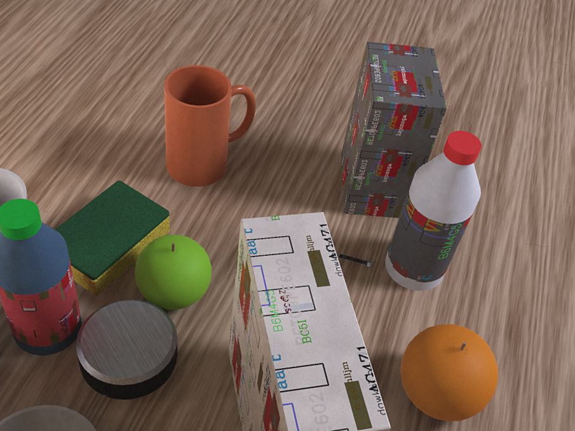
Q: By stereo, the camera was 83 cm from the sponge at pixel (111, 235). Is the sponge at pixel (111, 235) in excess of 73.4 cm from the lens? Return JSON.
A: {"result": true}
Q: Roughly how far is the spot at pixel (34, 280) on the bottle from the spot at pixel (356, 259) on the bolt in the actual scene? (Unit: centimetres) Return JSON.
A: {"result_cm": 38.9}
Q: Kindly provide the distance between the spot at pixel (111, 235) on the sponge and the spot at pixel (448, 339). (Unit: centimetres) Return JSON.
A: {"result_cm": 39.7}
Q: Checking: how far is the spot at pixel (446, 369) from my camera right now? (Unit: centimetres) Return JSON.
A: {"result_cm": 70.4}
